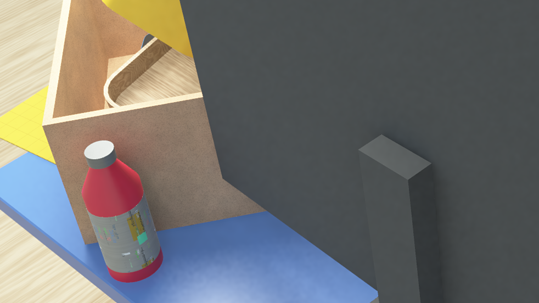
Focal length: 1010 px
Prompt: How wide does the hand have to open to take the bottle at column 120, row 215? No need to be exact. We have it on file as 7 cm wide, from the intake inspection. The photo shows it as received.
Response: 7 cm

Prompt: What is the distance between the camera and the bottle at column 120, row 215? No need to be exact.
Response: 123 cm

